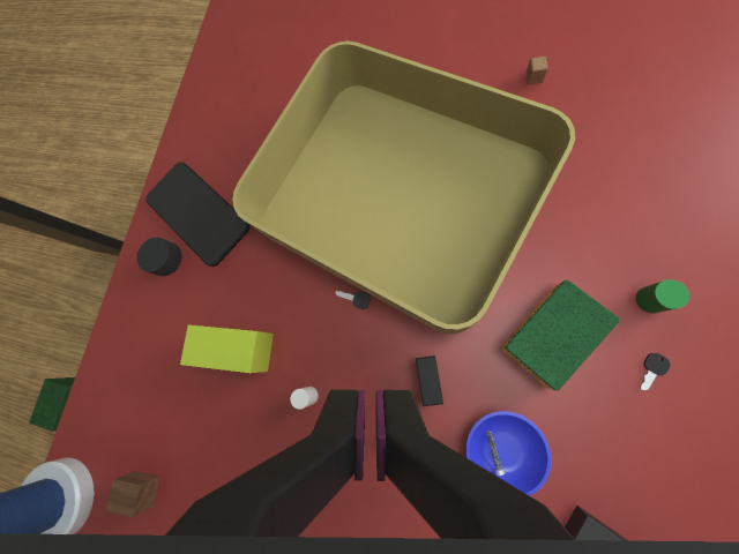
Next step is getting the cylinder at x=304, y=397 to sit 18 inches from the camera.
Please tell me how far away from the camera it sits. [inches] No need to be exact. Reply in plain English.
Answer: The distance from the camera to the cylinder at x=304, y=397 is 15 inches.
